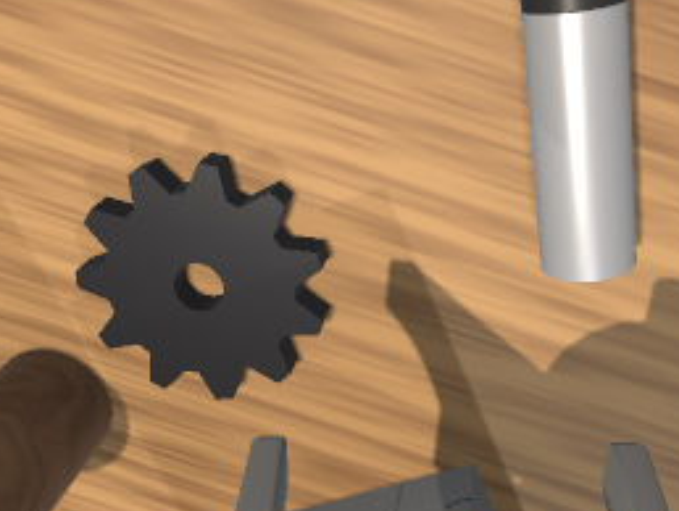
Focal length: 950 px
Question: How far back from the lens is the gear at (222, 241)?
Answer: 7.8 in

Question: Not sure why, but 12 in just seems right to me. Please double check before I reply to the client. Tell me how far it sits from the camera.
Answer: 7.8 in

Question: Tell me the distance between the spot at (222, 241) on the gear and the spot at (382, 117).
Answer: 1.6 in

